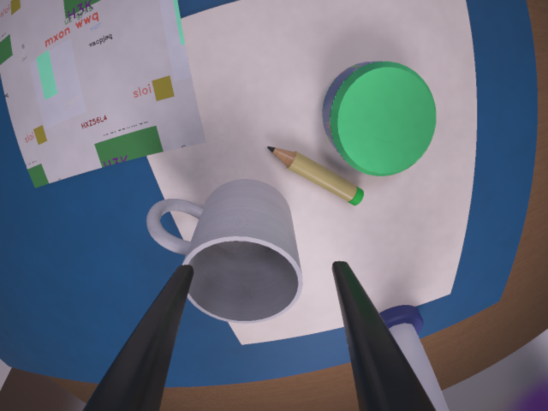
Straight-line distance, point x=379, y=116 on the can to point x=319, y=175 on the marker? About 65 millimeters apart.
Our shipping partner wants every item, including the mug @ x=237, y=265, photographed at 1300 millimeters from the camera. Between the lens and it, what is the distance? I'd say 242 millimeters.
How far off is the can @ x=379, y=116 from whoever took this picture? The can @ x=379, y=116 sits about 168 millimeters away.
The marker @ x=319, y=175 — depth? Around 208 millimeters.
